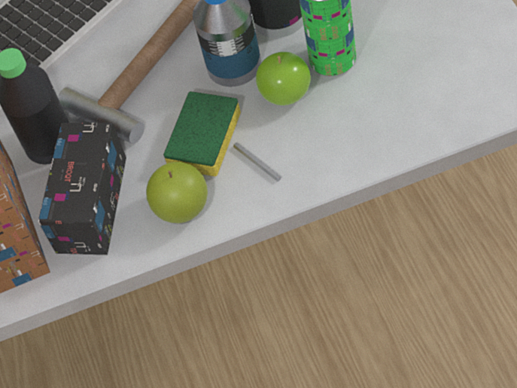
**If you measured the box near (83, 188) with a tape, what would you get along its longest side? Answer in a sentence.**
It comes to about 0.5 feet.

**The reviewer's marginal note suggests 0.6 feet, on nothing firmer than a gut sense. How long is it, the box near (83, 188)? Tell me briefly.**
0.5 feet or so.

